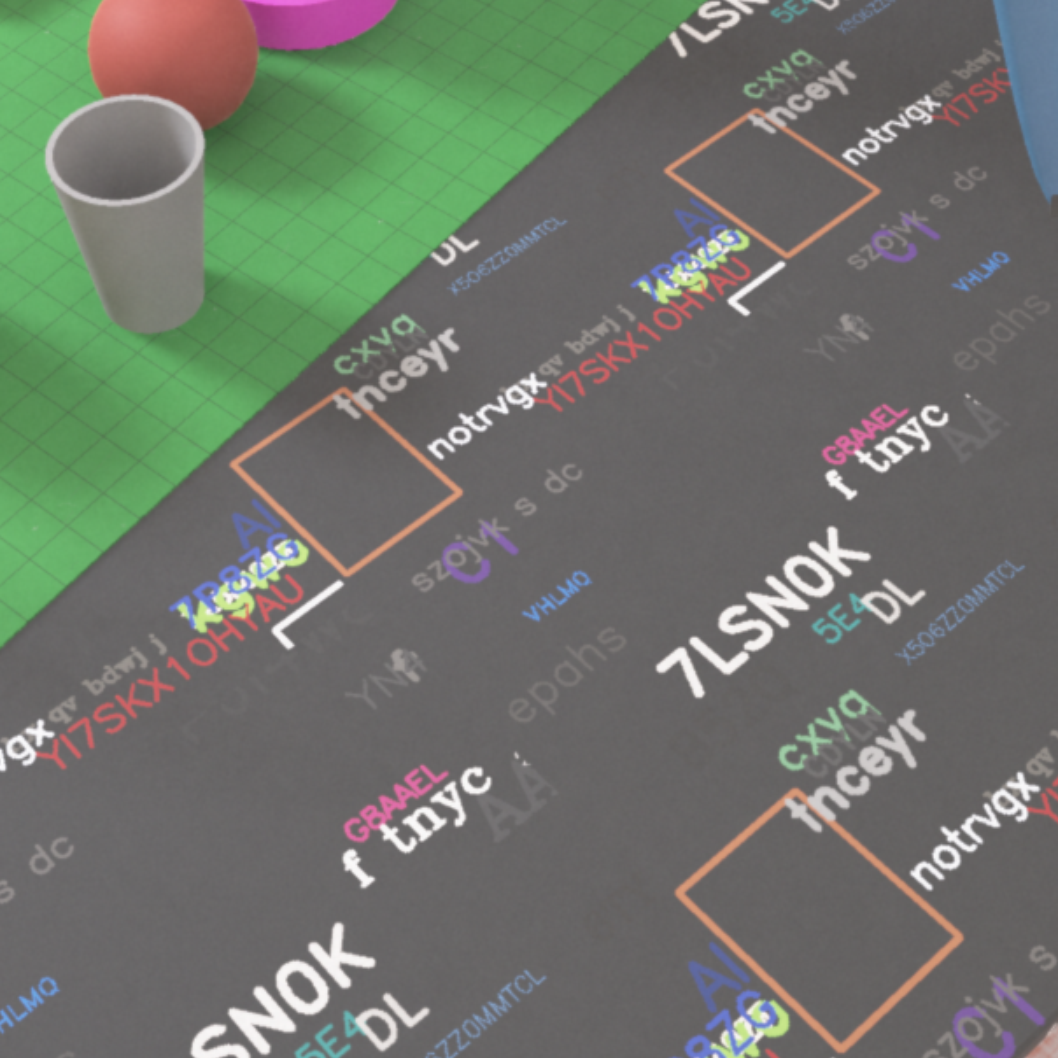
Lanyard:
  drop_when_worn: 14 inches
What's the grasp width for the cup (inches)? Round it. In reality, the cup is 2 inches wide.
